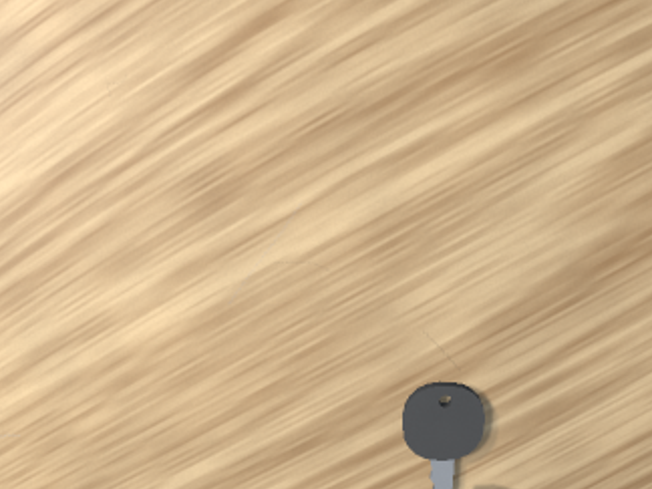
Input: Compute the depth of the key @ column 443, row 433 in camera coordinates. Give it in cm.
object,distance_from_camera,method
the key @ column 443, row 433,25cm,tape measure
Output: 25cm
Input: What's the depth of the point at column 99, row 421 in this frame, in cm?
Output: 25.8cm
